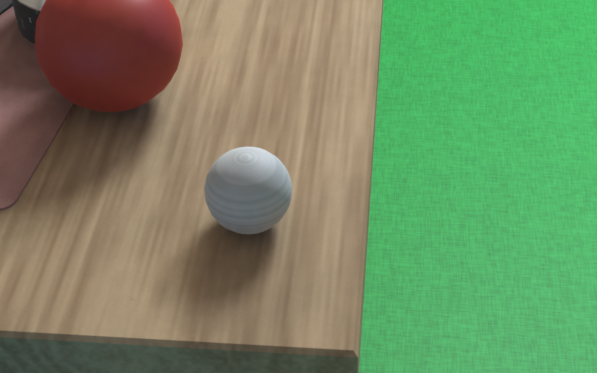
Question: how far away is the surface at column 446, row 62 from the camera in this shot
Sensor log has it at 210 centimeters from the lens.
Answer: Based on your figure, 210 centimeters.

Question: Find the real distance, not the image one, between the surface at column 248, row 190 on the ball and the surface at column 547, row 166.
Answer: I get 136 centimeters.

